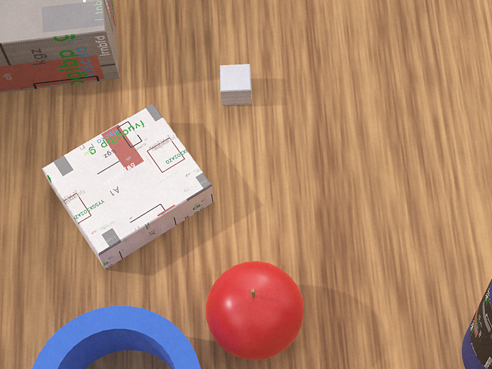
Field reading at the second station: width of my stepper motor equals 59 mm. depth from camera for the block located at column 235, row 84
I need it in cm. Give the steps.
Actual span ≈ 2.2 cm
Endpoints: (220, 85), (250, 84)
Span in the image = sqrt((250 - 220)^2 + (85 - 84)^2) = 30 px
Focal length ≈ 1100 px
Depth = focal length * actual span / span in the image = 1100 * 2.2 / 30 = 80.7 cm
